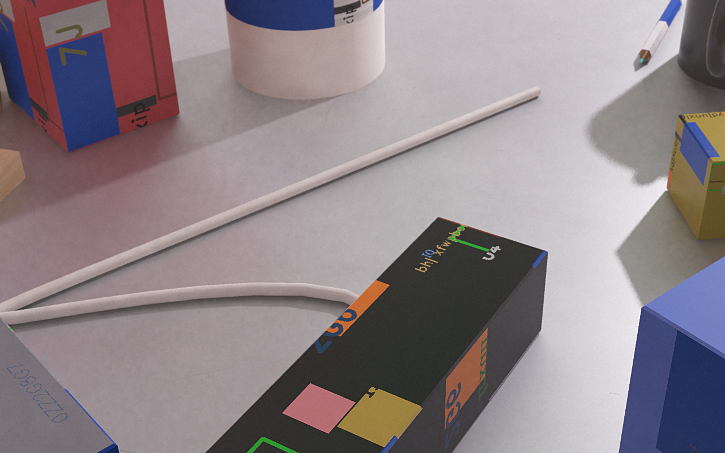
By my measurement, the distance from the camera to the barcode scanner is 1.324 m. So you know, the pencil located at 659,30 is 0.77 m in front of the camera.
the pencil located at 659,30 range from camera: 0.77 m
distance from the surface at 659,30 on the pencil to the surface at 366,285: 0.357 m
